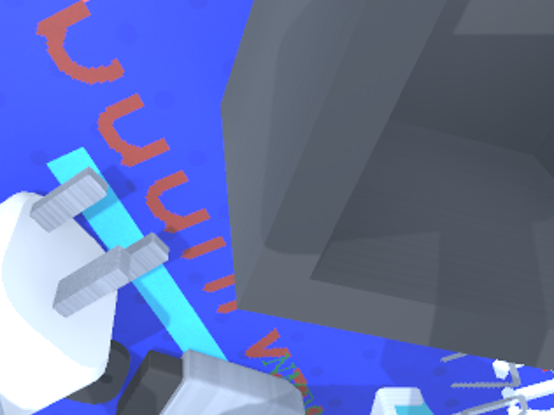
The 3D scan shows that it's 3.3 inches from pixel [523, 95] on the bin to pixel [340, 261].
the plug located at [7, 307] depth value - 5 inches
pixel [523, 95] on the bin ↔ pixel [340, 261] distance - 3.3 inches
